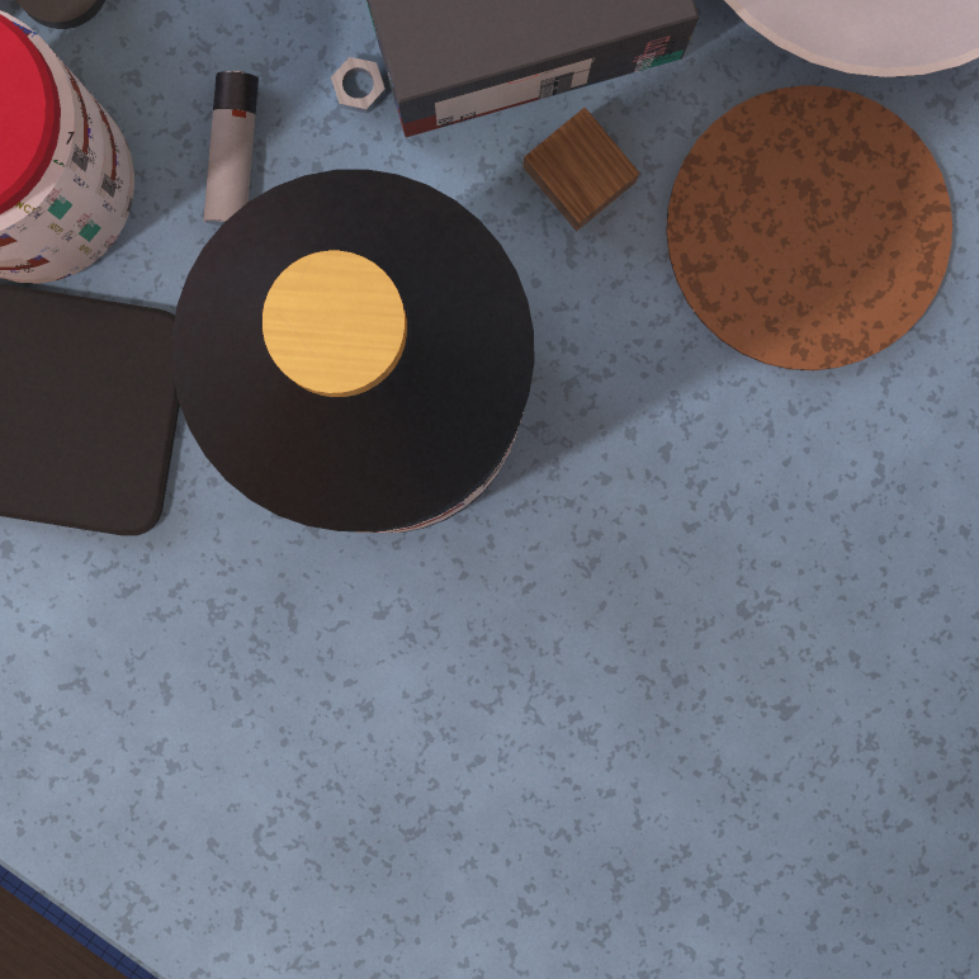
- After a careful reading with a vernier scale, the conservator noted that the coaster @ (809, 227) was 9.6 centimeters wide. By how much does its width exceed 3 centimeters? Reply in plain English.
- Going by the figure you gave, it's 6.6 centimeters.
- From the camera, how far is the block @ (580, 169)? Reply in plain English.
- The depth is 80.7 centimeters.
